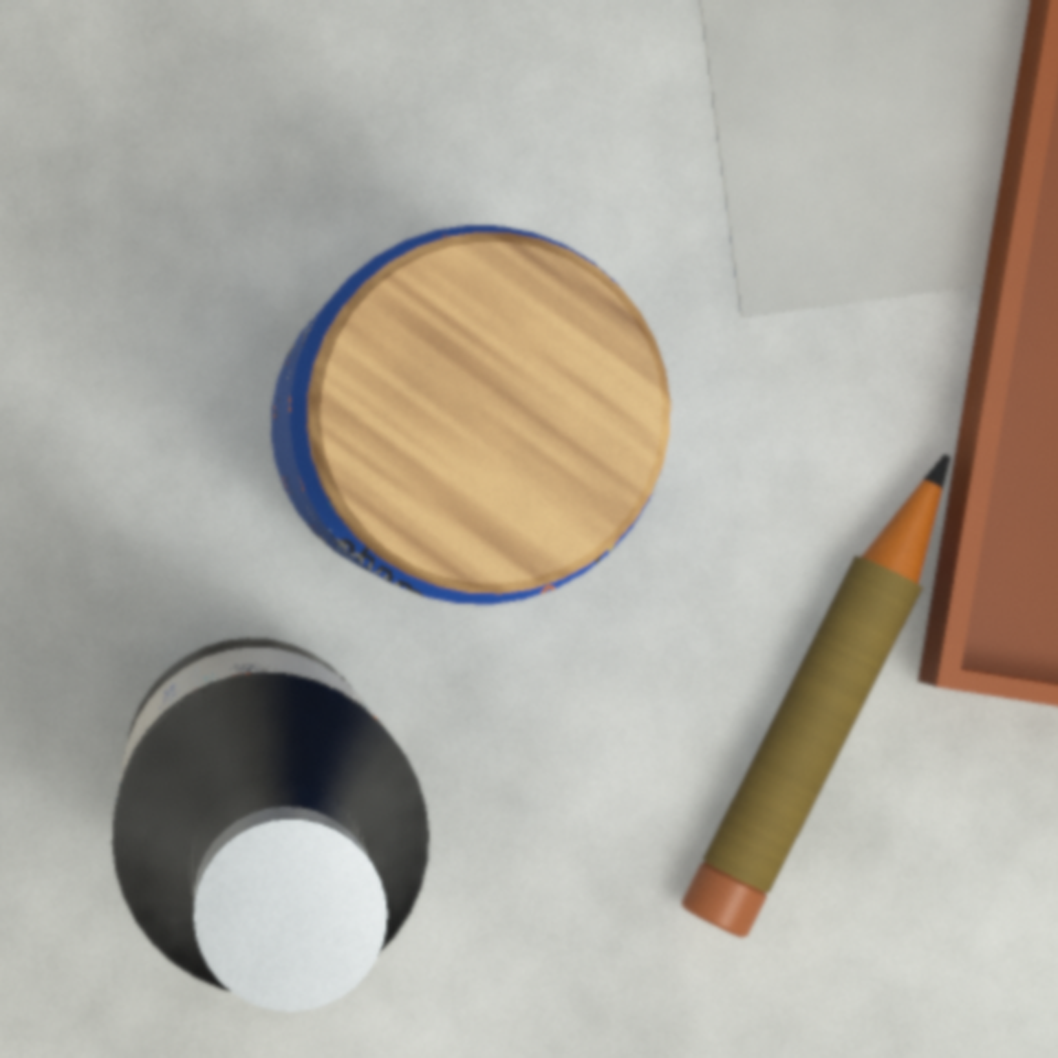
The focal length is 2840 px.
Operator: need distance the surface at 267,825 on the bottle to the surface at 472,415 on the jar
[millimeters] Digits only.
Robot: 119
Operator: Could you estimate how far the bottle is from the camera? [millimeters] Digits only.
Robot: 443
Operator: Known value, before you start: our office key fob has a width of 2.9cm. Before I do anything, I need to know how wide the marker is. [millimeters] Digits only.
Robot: 17
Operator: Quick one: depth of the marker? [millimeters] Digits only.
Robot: 657
